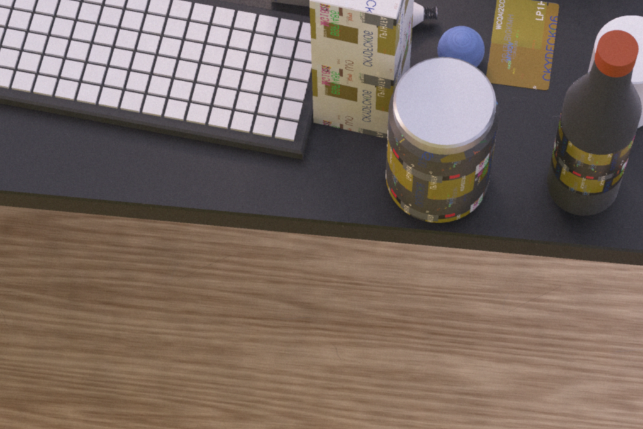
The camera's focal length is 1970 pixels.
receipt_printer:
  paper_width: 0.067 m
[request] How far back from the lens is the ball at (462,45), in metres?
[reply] Around 1.65 m
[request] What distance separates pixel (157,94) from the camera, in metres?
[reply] Around 1.66 m
